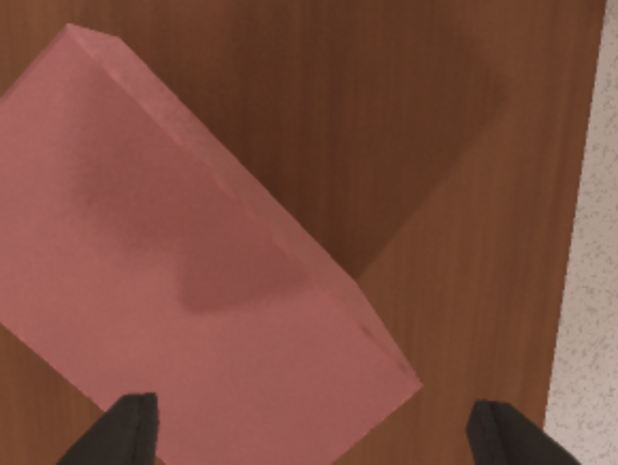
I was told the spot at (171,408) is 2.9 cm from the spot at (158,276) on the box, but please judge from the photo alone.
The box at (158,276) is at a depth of 10.7 cm.
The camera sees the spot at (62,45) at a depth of 9.8 cm.
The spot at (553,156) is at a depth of 17.3 cm.
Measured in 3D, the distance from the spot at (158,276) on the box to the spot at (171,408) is 2.2 cm.
